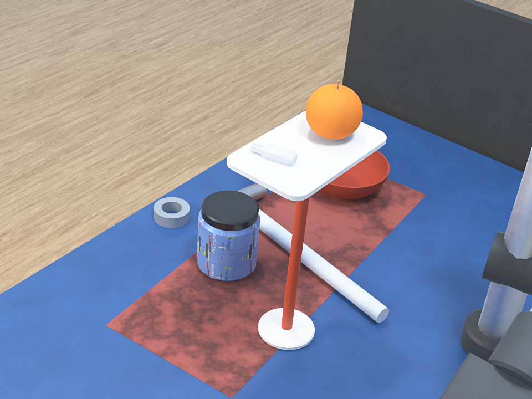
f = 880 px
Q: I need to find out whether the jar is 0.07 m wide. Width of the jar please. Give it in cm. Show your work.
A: Distance ≈ 124.9 cm
Endpoints: (198, 233), (258, 237)
Span in the image = √((258 - 198)² + (237 - 233)²) = 60 px
Actual span = distance · span in the image / focal length = 124.9 · 60 / 880 = 8.5 cm
